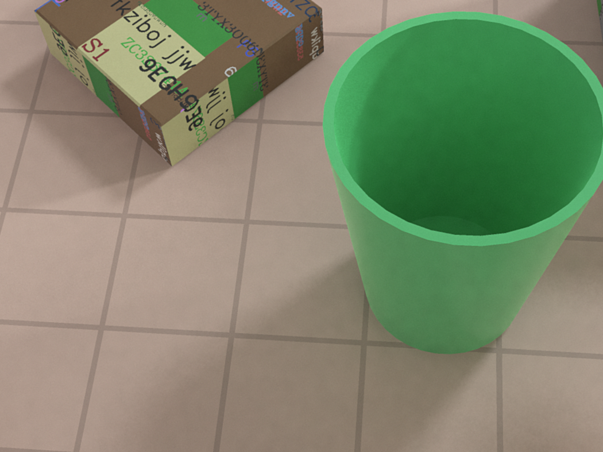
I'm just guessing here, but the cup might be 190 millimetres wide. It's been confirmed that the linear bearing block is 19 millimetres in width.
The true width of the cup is 77 millimetres.
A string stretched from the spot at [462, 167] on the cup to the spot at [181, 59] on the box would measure 114 millimetres.
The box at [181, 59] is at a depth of 386 millimetres.
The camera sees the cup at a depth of 352 millimetres.
